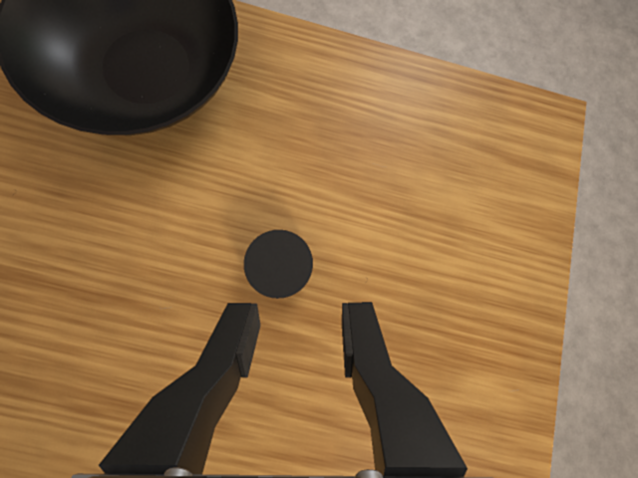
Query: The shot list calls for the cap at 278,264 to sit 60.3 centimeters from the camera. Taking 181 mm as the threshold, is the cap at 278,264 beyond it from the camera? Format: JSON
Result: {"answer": true}
